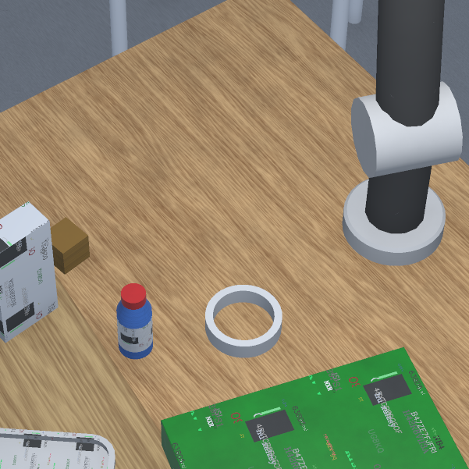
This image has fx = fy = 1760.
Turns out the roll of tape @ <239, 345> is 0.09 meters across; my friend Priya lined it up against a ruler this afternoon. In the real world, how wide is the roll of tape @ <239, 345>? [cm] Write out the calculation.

Real span: about 9.0 cm (from the question)
No estimate is needed, so the answer is 9.0 cm.
